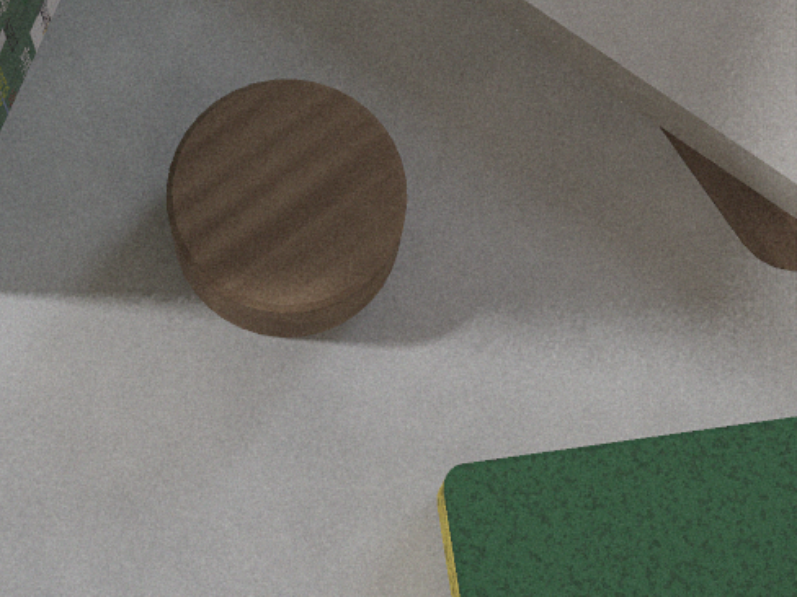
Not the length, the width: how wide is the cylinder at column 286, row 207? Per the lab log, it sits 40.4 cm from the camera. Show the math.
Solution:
Distance from the camera ~ 40.4 cm (as stated)
Endpoints: (167, 207), (405, 207)
Span in the image = 405 - 167 = 238 px
Focal length ~ 2420 px
True span = distance from the camera * span in the image / focal length = 40.4 * 238 / 2420 = 4.0 cm
